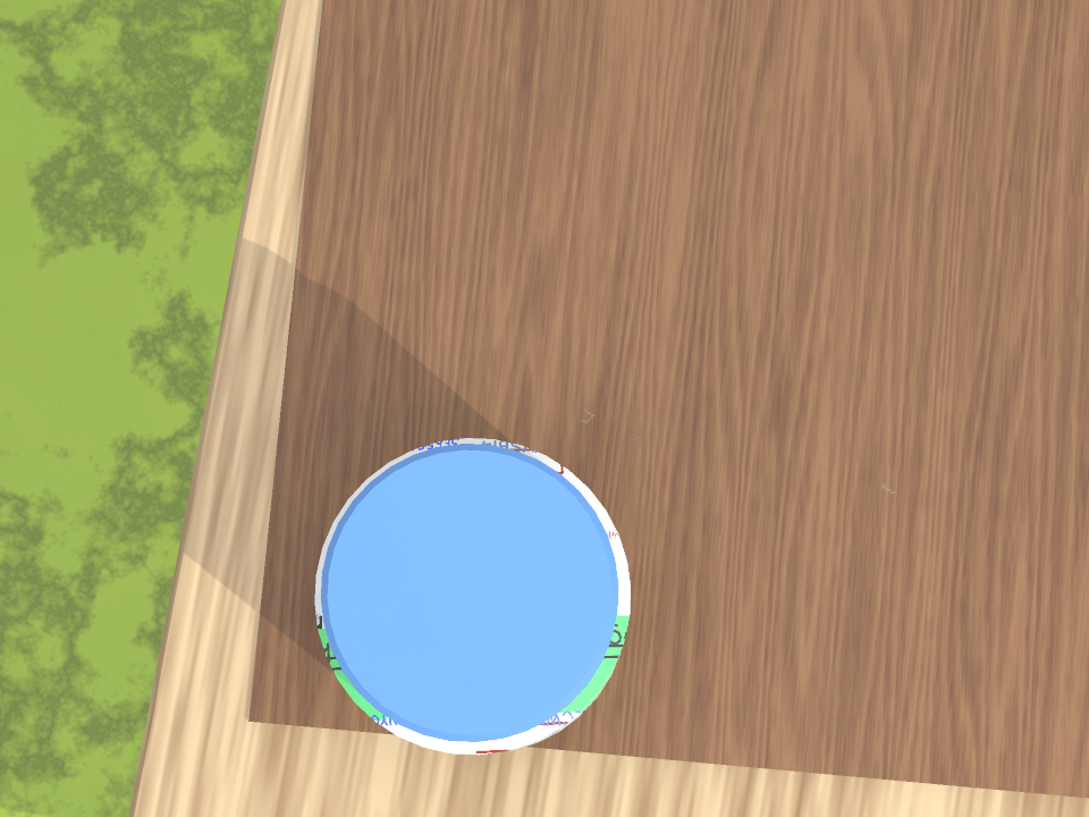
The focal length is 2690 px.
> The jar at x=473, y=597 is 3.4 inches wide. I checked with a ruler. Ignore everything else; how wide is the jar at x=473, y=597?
The true width of the jar at x=473, y=597 is 3.4 inches.
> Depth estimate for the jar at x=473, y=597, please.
The camera is separated from the jar at x=473, y=597 by 28.5 inches.
